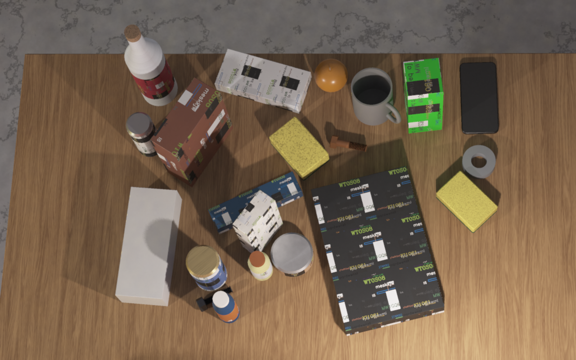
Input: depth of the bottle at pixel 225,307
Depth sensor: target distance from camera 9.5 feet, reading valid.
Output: It's 9.5 feet.
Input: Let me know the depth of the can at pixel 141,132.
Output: 9.9 feet from the camera.
